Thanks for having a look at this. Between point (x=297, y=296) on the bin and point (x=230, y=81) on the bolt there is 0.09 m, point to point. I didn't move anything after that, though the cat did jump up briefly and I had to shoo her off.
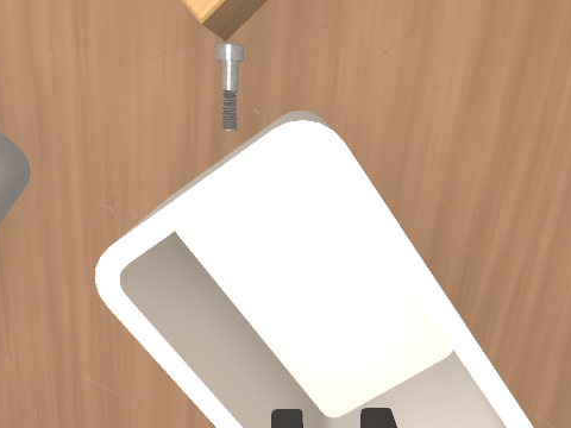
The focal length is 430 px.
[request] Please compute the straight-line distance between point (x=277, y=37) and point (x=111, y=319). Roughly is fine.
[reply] It comes to 0.14 m.
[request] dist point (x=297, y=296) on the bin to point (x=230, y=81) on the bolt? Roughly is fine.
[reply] 0.09 m, as you mentioned.
